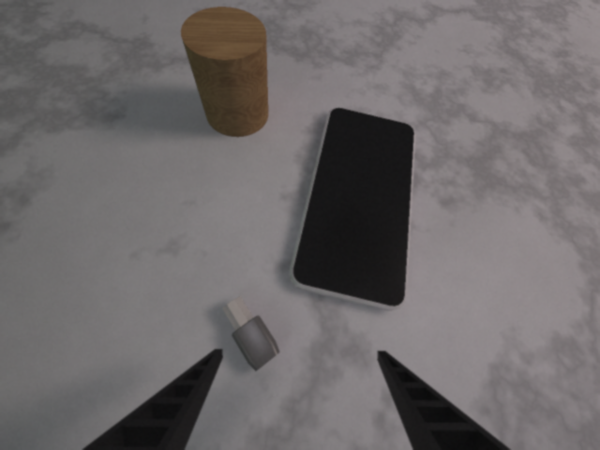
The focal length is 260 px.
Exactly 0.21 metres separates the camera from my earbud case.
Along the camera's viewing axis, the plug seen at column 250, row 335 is 0.144 metres out.
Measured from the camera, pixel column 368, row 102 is 0.239 metres away.
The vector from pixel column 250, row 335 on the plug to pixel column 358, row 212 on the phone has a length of 0.105 metres.
